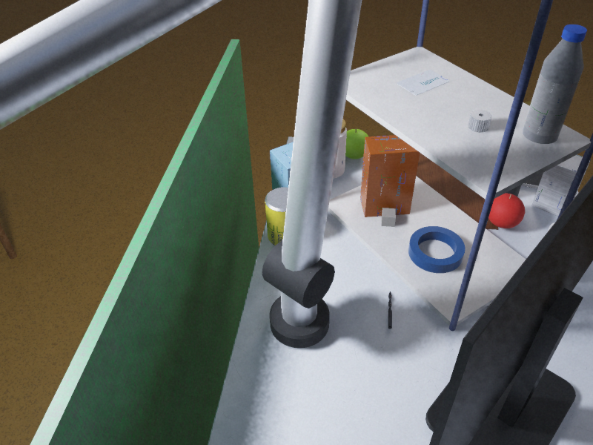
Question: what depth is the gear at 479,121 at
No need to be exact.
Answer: about 90 cm

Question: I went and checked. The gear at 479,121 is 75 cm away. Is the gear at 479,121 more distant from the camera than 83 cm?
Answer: no

